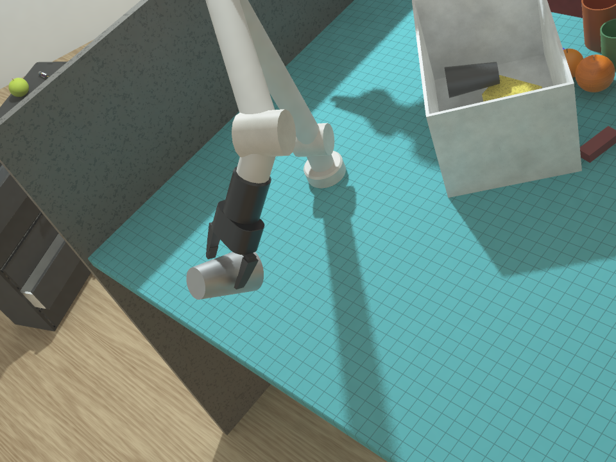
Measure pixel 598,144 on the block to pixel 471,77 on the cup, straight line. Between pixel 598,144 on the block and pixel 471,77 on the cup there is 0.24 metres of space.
0.24 metres

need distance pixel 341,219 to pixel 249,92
0.425 metres

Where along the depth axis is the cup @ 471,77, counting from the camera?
1.344 metres

